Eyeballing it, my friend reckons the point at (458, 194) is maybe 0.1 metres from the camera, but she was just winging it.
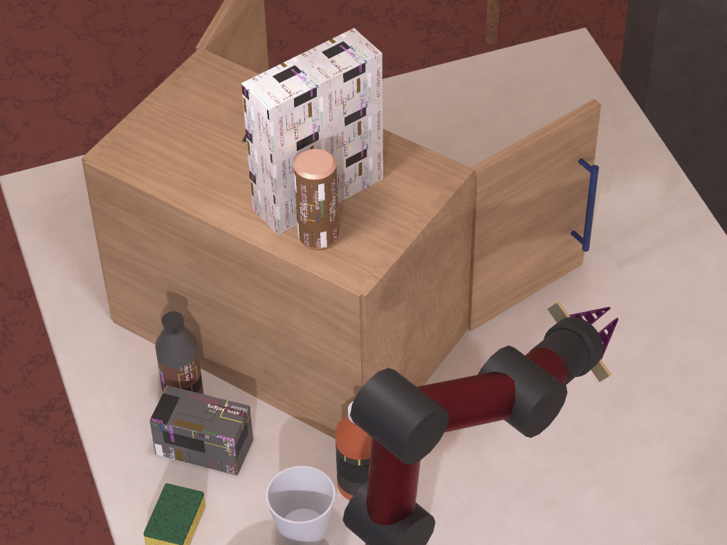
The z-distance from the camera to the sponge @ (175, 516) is 2.4 metres.
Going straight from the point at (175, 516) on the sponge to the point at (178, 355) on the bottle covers 0.2 metres.
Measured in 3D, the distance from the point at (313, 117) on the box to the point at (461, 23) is 2.1 metres.
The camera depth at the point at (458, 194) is 2.4 metres.
